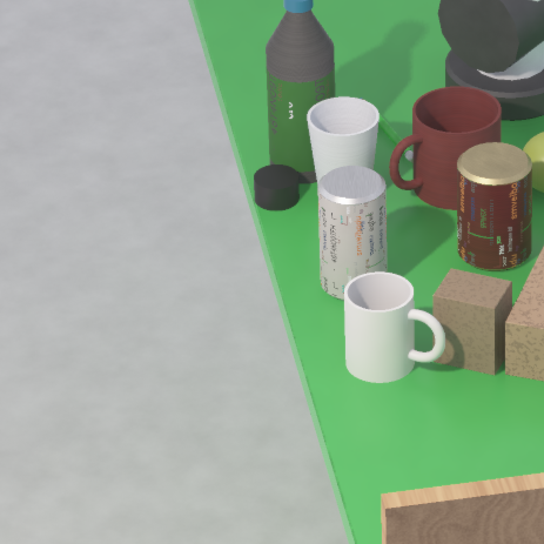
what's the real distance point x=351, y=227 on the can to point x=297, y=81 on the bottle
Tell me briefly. Around 0.22 metres, point to point.
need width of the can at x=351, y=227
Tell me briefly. My estimate is 0.06 metres.
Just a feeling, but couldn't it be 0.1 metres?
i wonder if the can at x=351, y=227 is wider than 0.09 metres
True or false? False.
